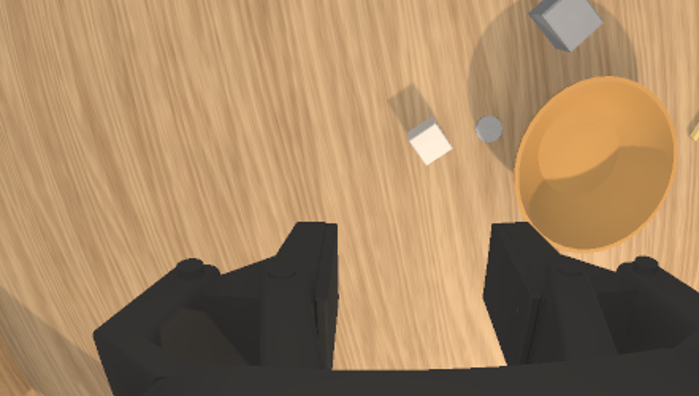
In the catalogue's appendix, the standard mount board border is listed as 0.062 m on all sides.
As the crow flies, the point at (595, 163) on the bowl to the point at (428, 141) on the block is 0.127 m.
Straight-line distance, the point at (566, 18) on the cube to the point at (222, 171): 0.248 m.
